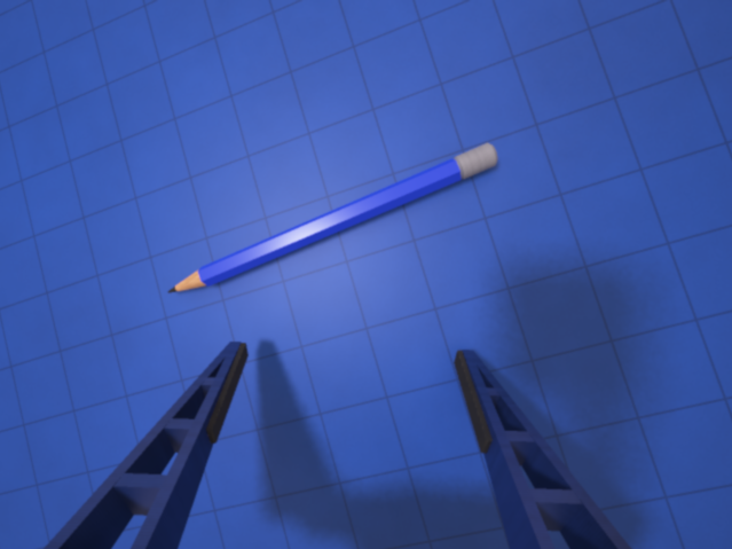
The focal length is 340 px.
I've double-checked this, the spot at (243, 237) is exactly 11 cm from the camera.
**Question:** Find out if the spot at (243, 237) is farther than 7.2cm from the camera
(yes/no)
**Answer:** yes

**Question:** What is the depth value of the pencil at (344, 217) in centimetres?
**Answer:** 10cm

